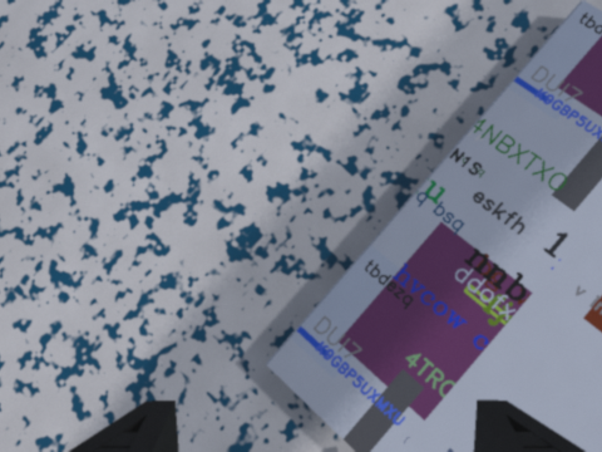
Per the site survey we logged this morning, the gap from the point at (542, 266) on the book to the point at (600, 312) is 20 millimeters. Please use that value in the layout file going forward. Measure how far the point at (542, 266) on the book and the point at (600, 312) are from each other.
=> 20 millimeters.
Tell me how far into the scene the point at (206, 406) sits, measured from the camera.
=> Roughly 217 millimeters.
